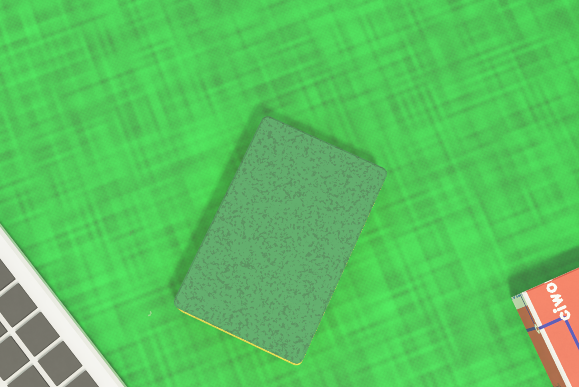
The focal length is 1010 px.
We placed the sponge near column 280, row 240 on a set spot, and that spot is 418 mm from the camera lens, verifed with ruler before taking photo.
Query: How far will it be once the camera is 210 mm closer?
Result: 208 mm.
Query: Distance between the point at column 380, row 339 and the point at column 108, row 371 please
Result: 116 mm.
